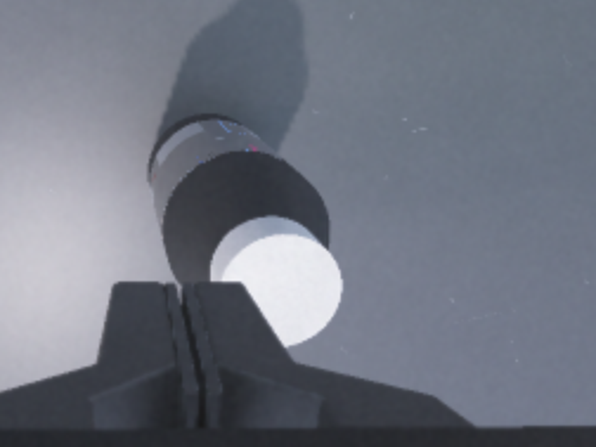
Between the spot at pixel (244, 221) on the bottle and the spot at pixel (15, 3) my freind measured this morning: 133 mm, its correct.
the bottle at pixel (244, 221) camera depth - 162 mm.
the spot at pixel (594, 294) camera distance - 333 mm.
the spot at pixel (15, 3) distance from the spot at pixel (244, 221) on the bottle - 133 mm.
